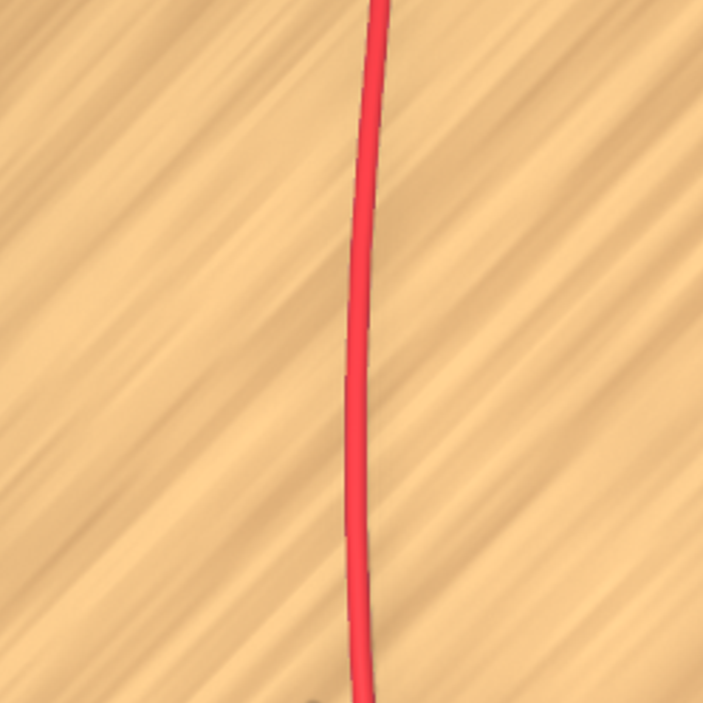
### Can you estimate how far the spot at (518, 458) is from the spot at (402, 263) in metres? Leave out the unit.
0.038

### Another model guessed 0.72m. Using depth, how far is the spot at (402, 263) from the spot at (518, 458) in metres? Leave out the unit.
0.038

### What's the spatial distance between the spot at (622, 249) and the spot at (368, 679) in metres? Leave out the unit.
0.082

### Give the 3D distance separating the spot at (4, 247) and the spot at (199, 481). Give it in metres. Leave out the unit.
0.057

